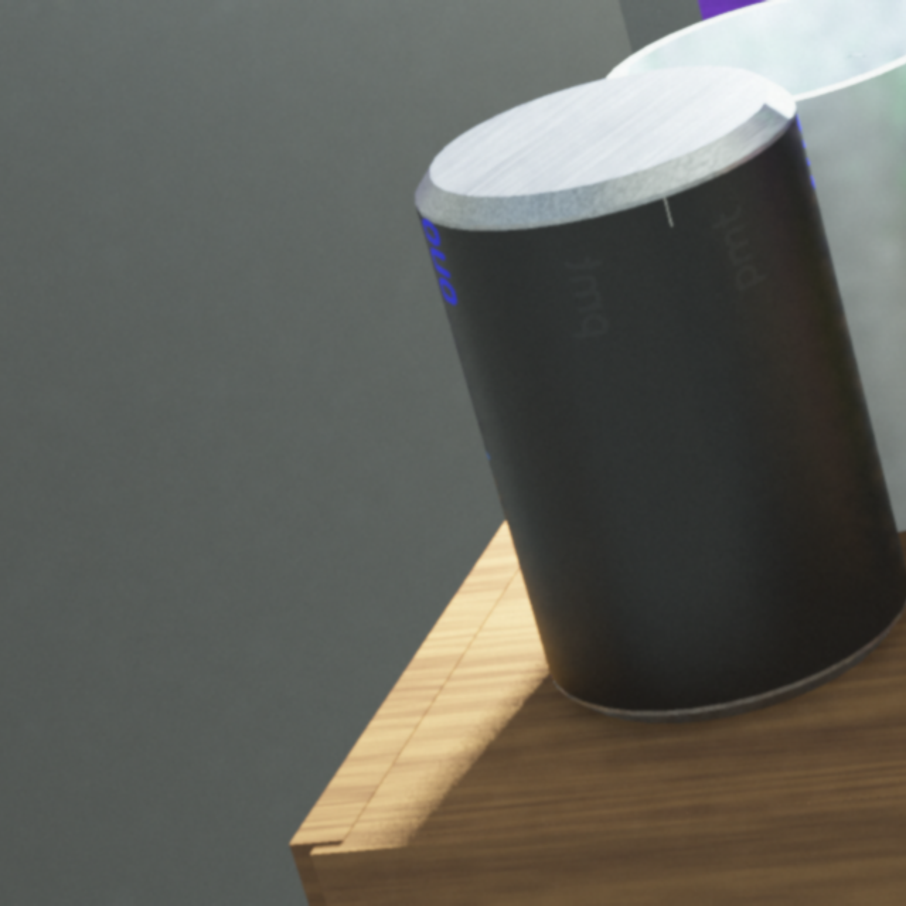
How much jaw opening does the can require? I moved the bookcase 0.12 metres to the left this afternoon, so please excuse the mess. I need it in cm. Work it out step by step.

Distance from the camera ~ 66.1 cm
Endpoints: (484, 444), (853, 351)
Span in the image = sqrt((853 - 484)**2 + (444 - 351)**2) = 381 px
Focal length ~ 3470 px
True span = distance from the camera * span in the image / focal length = 66.1 * 381 / 3470 = 7.3 cm
